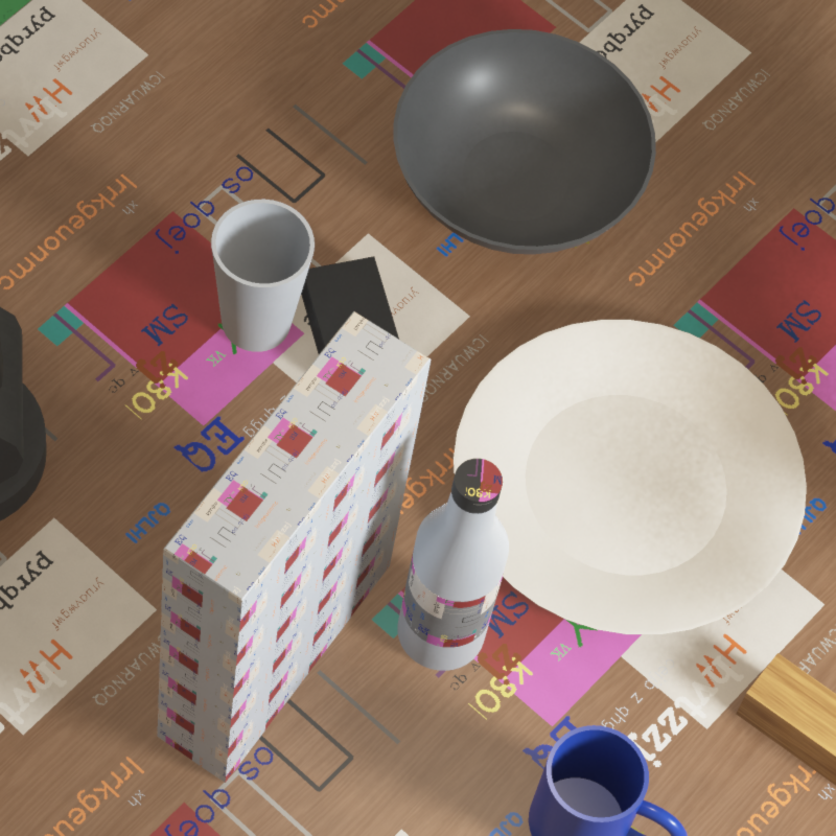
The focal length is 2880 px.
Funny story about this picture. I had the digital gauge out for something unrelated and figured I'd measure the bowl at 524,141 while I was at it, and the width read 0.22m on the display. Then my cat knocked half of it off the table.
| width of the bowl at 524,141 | 0.22m |
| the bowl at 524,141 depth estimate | 2.5m |
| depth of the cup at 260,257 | 2.38m |
